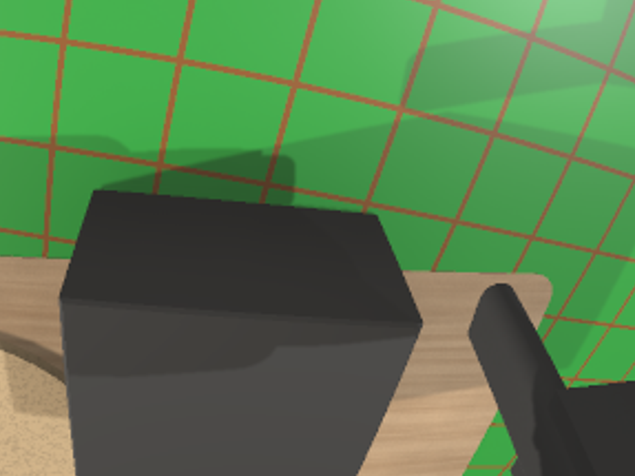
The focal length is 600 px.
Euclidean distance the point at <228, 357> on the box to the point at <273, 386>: 1.3 cm.
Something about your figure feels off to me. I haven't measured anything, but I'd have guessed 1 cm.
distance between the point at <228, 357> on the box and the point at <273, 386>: 1.3 cm.
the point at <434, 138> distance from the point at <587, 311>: 9.1 cm.
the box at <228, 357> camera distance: 11.8 cm.
